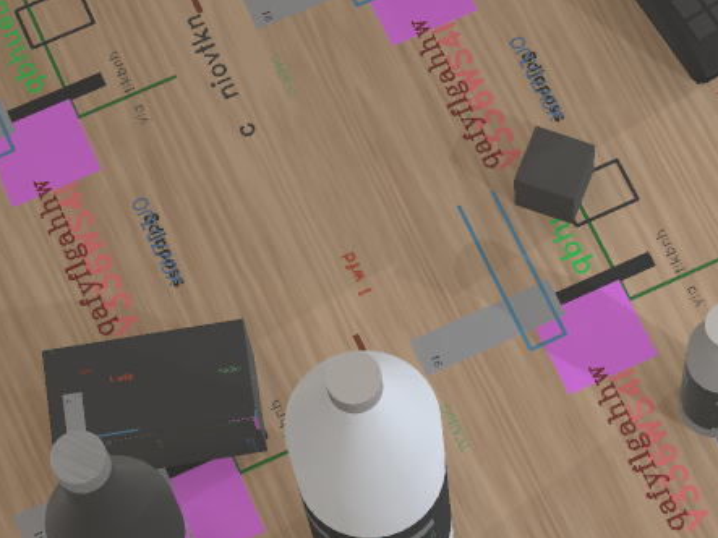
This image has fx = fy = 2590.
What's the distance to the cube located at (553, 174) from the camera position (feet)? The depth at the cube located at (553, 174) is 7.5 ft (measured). You said it's 7.5 ft.
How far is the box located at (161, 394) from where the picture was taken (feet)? Depth: 7.2 ft.
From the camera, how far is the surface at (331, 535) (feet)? 6.7 ft.
